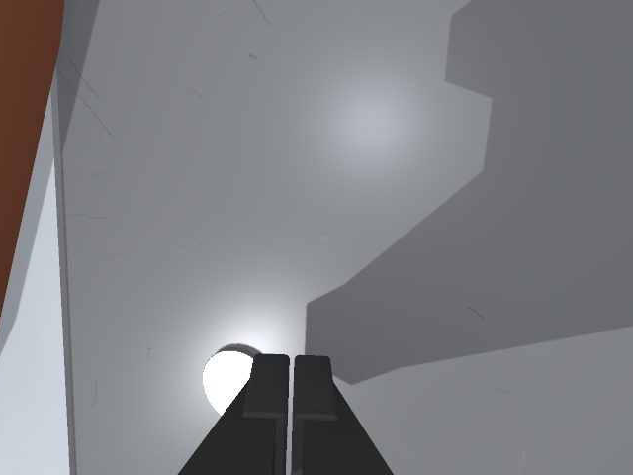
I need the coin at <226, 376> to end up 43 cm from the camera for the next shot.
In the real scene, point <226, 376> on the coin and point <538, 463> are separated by 7 cm, point to point.
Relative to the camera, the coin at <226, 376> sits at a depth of 11 cm.
